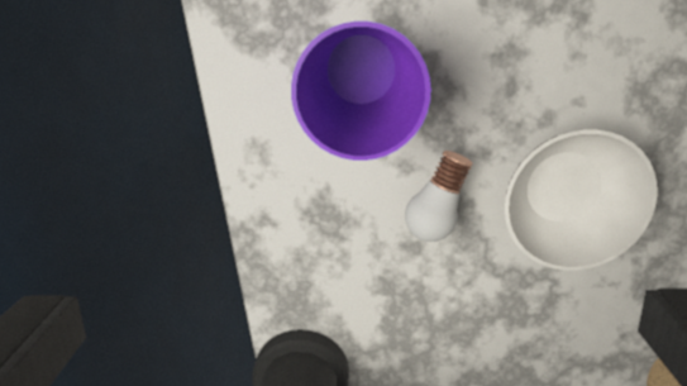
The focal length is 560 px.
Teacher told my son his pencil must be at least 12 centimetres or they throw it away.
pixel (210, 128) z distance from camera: 46 centimetres
